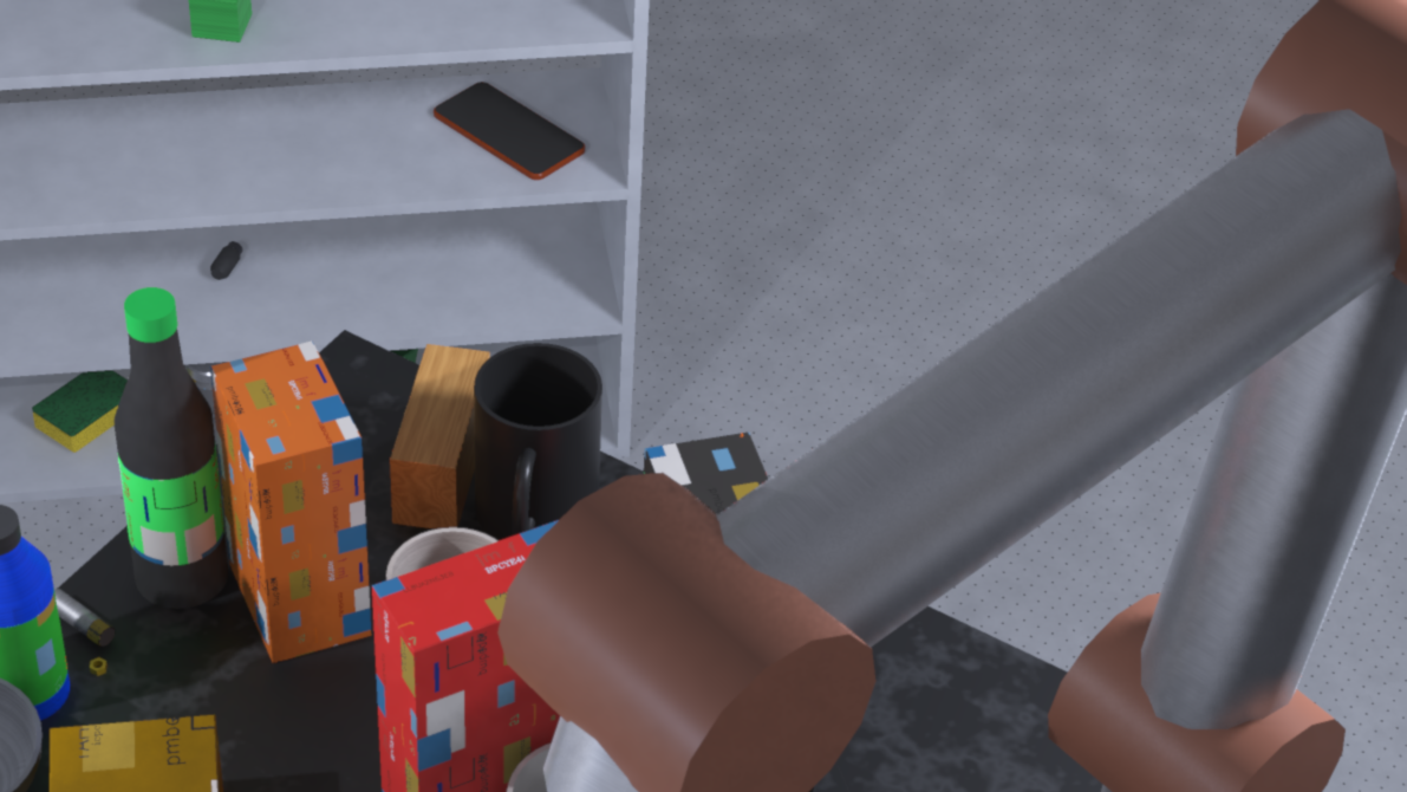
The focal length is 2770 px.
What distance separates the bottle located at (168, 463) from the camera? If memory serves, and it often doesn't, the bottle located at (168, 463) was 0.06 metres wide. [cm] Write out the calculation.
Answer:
Physical span ~ 5.8 cm
Opposite edges: (118, 454), (213, 441)
Apparent span = sqrt((213 - 118)**2 + (454 - 441)**2) = 96 px
Distance from the camera = focal length * physical span / apparent span = 2770 * 5.8 / 96 = 167.4 cm
